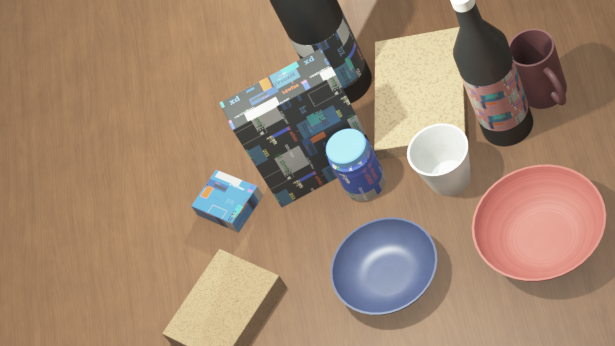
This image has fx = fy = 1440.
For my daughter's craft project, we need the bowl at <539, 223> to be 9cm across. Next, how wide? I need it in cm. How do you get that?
Distance from the camera ~ 195.3 cm
Edge pixels: (472, 223), (605, 223)
Apparent size = 605 - 472 = 133 px
Physical size = distance from the camera * apparent size / focal length = 195.3 * 133 / 1440 = 18.0 cm
